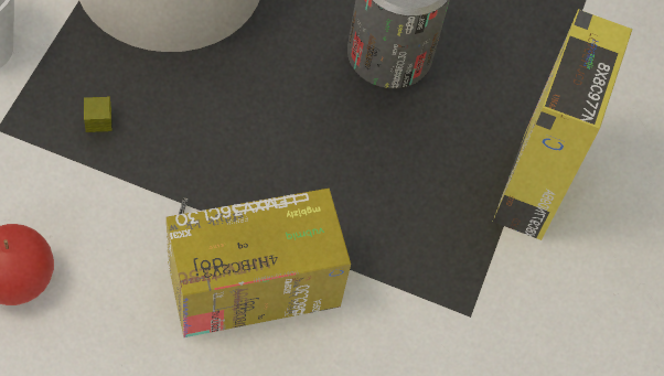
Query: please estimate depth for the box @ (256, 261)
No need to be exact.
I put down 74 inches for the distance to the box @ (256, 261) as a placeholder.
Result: 35 inches
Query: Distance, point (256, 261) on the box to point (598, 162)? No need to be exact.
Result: 13 inches
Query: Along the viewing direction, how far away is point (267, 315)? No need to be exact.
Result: 37 inches
